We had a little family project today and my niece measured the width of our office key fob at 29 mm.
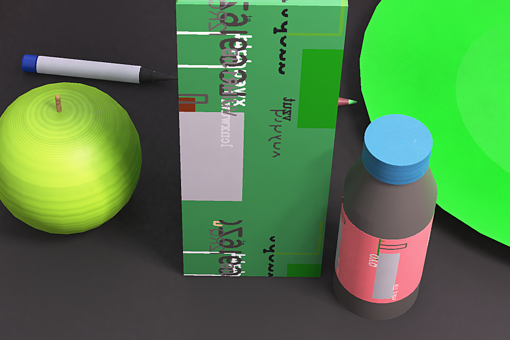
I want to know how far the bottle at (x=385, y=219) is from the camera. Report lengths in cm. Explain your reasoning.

Physical size ≈ 4.2 cm
Edges: (341, 211), (432, 223)
Size in the image = √((432 - 341)² + (223 - 211)²) = 92 px
Focal length ≈ 1330 px
Distance from the camera = focal length · physical size / size in the image = 1330 · 4.2 / 92 = 60.7 cm
